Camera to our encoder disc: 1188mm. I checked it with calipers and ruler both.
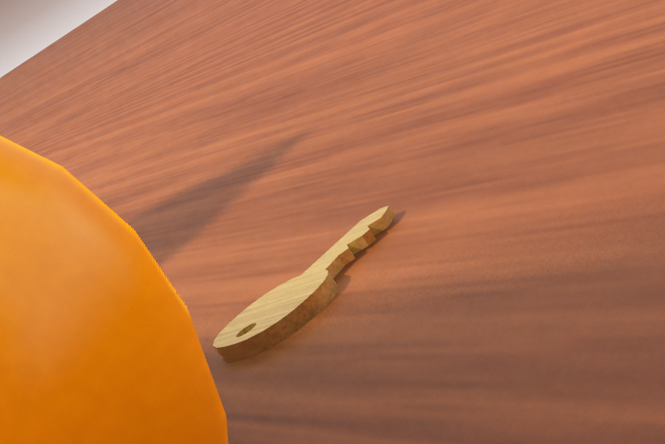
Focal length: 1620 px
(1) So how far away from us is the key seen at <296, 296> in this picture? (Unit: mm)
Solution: 266mm
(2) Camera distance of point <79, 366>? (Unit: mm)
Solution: 134mm
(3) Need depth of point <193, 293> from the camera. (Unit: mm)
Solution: 335mm
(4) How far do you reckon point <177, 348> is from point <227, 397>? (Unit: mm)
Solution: 103mm
